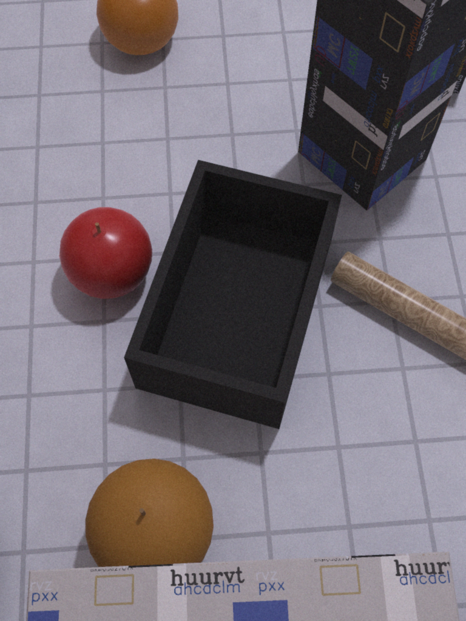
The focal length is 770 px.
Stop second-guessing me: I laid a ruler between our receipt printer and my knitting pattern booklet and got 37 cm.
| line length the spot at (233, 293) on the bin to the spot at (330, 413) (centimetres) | 11.1 |
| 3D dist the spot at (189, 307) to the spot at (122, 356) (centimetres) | 5.9 |
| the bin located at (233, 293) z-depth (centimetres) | 55.8 |
